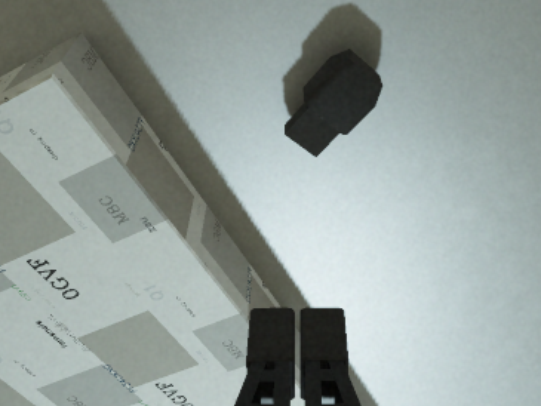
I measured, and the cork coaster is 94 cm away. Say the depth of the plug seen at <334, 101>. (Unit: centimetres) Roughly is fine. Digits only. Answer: 19
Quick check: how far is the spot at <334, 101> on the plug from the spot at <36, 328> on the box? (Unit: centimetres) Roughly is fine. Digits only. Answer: 14
